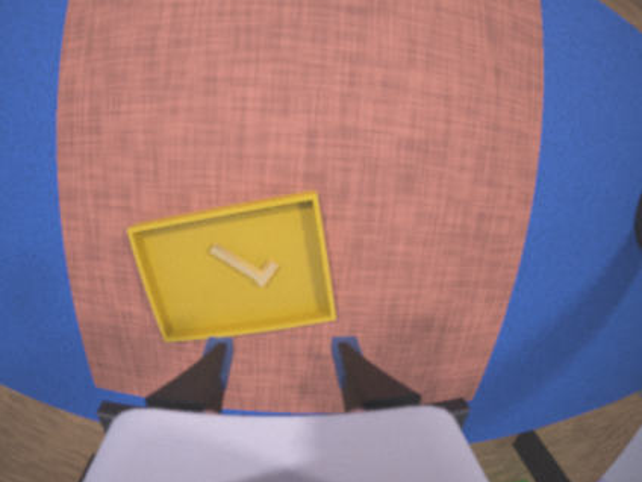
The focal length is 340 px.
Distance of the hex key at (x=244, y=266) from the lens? 22.8 centimetres
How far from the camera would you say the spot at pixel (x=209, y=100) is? 20.2 centimetres
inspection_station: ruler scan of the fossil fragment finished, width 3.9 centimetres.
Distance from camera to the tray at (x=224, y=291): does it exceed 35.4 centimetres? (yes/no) no
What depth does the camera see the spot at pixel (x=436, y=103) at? 21.7 centimetres
